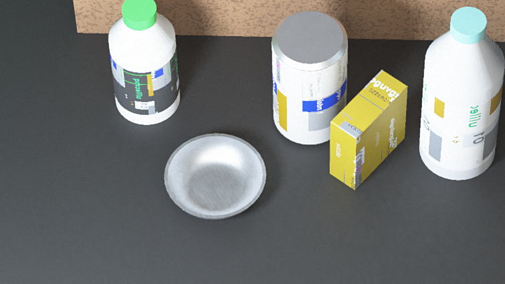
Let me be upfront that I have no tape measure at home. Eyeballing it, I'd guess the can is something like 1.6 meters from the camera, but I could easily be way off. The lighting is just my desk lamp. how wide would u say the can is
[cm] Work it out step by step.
Distance from the camera ≈ 203.2 cm
Edge pixels: (273, 77), (346, 77)
Size in the image = 346 - 273 = 73 px
Focal length ≈ 2320 px
True size = distance from the camera · size in the image / focal length = 203.2 · 73 / 2320 = 6.4 cm
